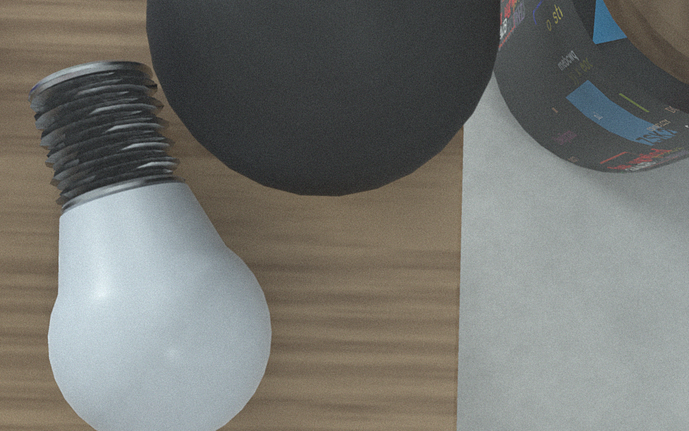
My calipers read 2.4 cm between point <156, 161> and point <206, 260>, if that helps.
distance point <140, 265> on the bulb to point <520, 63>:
13.8 cm.
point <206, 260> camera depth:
14.8 cm.
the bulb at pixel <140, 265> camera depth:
14.3 cm.
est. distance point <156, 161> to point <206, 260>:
2.4 cm.
